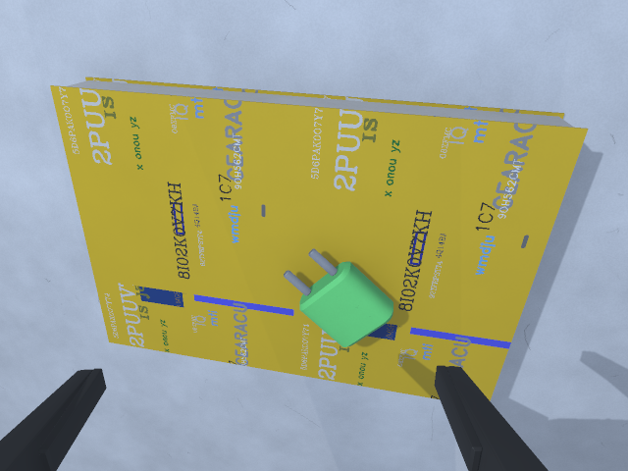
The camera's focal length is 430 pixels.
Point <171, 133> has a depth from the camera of 20.4 cm.
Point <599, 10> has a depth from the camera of 18 cm.
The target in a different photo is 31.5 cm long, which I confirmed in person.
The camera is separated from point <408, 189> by 19.8 cm.
